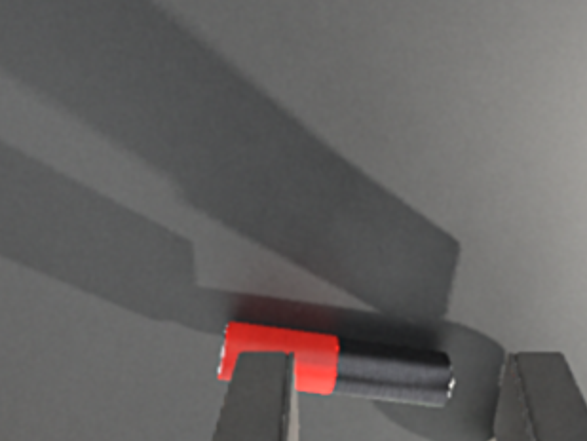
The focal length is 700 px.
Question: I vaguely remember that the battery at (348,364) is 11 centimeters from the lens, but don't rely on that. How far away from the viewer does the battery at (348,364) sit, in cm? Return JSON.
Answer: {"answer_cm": 13.6}

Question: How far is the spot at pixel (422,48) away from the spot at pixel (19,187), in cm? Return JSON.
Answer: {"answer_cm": 7.1}

